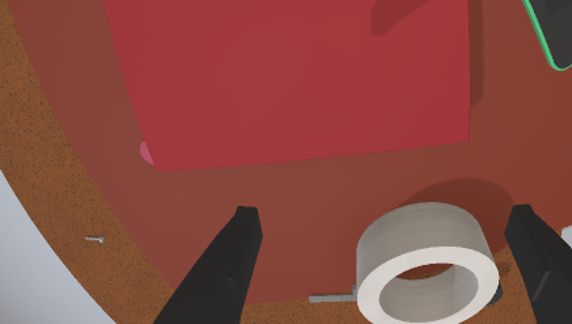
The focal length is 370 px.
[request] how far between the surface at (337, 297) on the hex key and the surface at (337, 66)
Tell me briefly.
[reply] It comes to 22.8 centimeters.
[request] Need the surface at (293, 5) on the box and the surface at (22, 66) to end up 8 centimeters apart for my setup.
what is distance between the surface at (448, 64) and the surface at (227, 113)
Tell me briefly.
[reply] About 12.6 centimeters apart.
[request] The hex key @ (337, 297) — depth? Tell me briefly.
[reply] Looks like 32.7 centimeters.
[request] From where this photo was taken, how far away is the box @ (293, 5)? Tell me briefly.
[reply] I'd estimate 17.1 centimeters.
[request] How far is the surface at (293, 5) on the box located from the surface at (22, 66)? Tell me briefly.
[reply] roughly 25.4 centimeters
